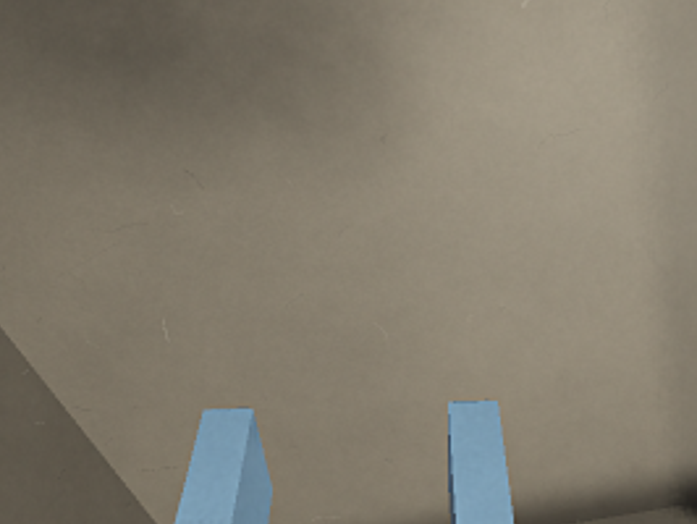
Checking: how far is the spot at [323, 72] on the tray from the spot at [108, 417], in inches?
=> Just about 4.4 inches.
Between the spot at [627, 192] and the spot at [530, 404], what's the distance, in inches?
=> Looks like 2.6 inches.
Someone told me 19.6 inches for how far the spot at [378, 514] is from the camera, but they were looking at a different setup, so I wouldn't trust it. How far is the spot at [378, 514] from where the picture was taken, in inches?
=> That's 8.9 inches.
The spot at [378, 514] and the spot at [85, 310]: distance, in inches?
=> Somewhere around 4.1 inches.
